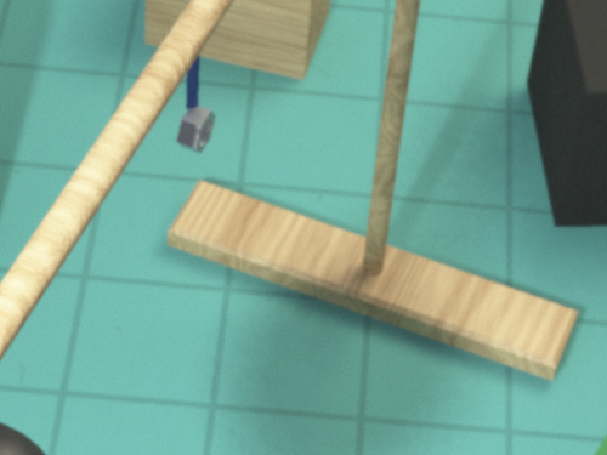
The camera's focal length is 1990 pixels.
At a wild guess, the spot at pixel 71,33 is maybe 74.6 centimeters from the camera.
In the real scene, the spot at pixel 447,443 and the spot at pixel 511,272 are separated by 8.8 centimeters, point to point.
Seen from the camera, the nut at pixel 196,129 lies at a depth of 46 centimeters.
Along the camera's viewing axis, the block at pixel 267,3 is 82.5 centimeters out.
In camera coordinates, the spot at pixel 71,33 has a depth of 86.4 centimeters.
